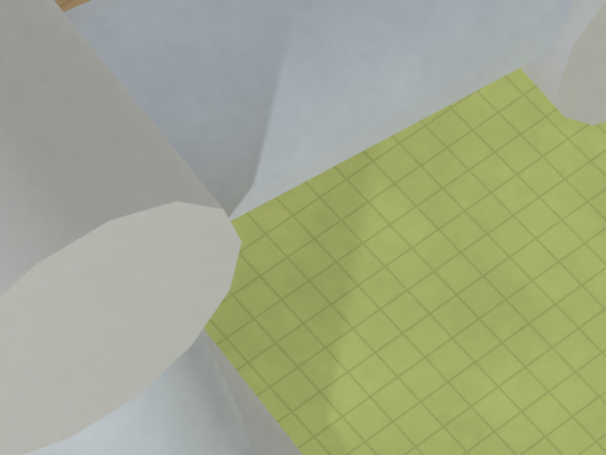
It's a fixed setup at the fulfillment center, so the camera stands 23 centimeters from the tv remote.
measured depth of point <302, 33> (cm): 82.7
